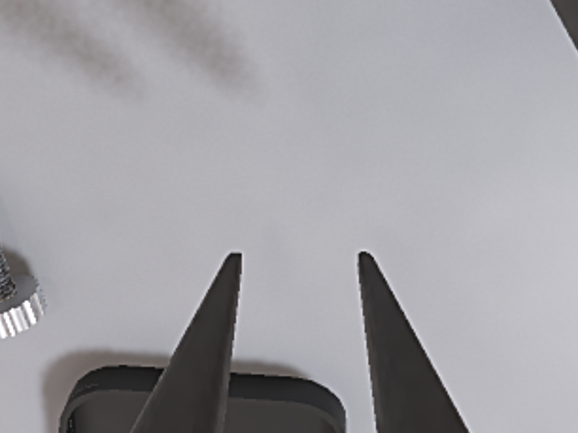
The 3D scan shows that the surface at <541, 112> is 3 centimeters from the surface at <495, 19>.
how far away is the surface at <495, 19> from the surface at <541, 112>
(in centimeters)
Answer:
3 centimeters
